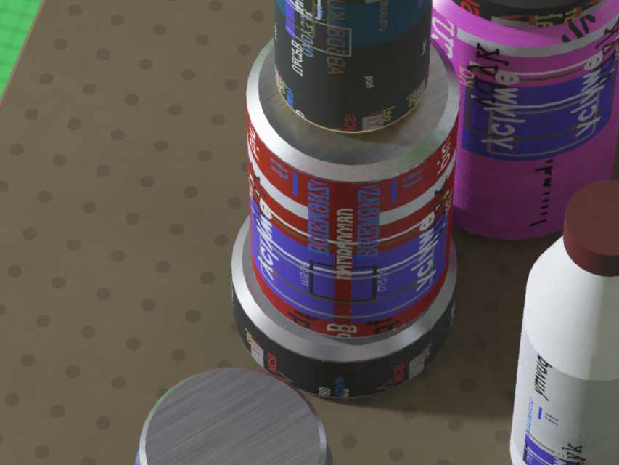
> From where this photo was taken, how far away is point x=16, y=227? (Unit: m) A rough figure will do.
1.22
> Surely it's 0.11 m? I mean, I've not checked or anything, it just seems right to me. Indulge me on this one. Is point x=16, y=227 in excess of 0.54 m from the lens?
Yes
